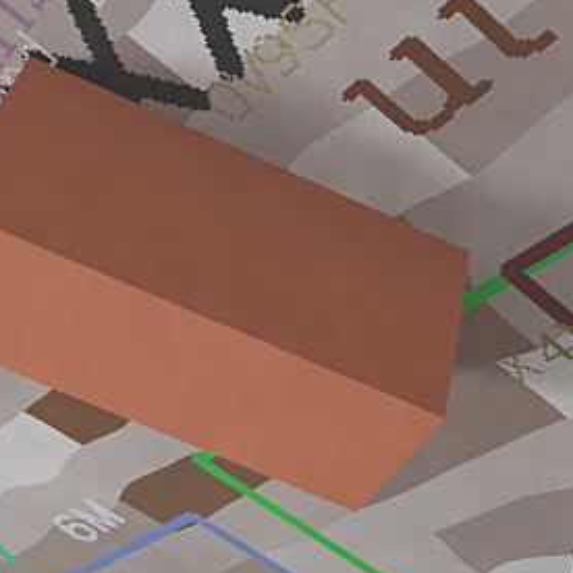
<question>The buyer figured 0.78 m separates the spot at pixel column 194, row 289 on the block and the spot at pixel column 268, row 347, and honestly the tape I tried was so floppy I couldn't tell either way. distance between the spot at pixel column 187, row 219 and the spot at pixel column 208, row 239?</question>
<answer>0.005 m</answer>
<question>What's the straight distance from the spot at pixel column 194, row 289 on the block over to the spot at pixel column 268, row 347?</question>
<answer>0.015 m</answer>
